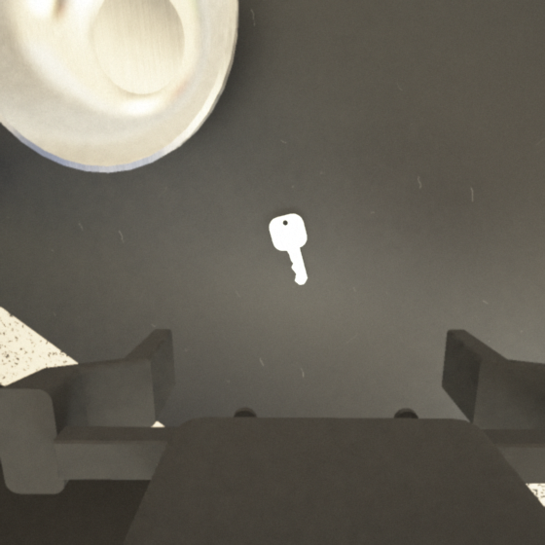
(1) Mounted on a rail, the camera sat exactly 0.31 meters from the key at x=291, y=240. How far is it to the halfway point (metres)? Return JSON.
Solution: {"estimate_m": 0.155}
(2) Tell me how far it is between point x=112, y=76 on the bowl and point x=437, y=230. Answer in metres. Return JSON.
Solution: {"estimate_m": 0.272}
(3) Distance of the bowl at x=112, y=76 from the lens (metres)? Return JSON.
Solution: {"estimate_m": 0.294}
